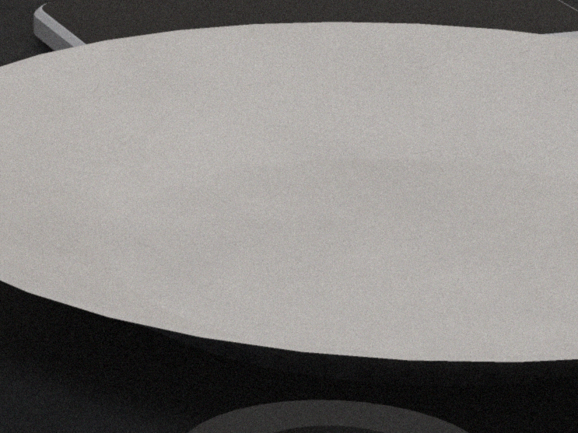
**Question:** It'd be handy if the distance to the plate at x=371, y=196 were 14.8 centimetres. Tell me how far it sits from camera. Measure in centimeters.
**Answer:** Its depth is about 86.2 centimetres.

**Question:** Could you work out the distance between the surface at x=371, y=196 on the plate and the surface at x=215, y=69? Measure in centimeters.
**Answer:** Somewhere around 6.5 centimetres.

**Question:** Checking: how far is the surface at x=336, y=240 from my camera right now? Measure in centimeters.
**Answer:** I'd say 83.2 centimetres.

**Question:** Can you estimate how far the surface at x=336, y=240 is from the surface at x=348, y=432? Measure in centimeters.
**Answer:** Roughly 14.7 centimetres in a straight line.

